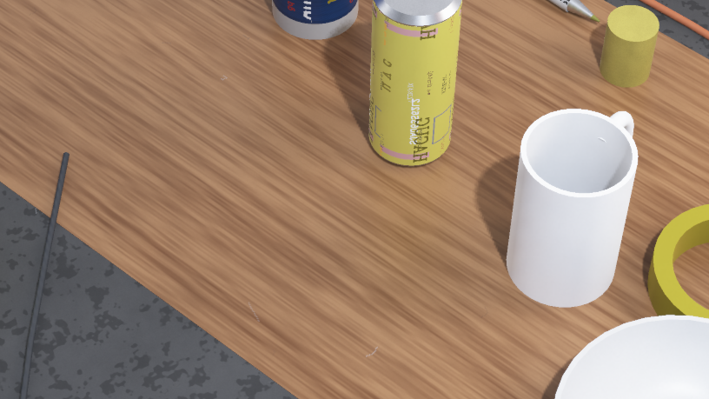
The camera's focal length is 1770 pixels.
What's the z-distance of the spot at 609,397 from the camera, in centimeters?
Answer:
100.8 centimeters
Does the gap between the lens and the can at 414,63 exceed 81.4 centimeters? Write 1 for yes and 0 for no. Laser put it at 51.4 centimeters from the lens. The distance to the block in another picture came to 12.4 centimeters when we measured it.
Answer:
0
